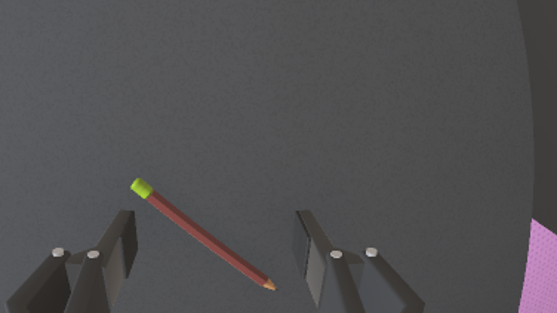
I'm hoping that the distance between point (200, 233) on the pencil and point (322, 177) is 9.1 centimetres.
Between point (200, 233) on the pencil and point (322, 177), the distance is 6.7 centimetres.
